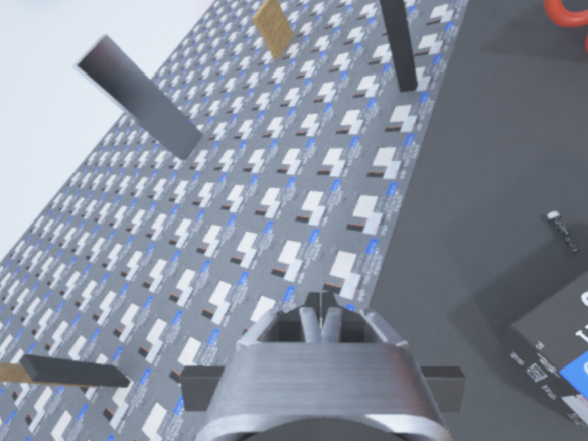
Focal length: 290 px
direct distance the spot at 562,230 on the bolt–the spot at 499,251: 3.7 centimeters.
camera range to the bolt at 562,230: 16.9 centimeters.
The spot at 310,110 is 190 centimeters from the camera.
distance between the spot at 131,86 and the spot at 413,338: 235.5 centimeters.
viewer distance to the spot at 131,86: 202.1 centimeters.
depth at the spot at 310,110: 190 centimeters.
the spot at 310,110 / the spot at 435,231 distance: 183.5 centimeters.
